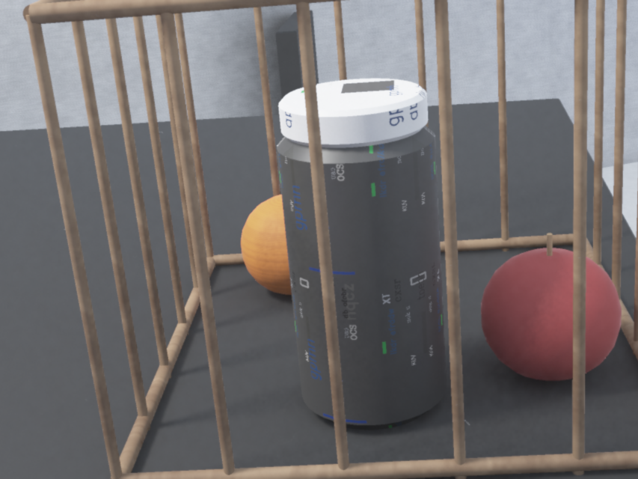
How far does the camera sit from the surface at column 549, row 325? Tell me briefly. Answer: Roughly 17 inches from the viewpoint.
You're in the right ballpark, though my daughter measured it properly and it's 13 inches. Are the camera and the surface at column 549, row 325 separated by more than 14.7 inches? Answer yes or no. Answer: no
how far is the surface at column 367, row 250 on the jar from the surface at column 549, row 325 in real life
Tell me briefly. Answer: It comes to 2.8 inches.
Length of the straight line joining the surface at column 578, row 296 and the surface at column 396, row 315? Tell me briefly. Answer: 2.4 inches
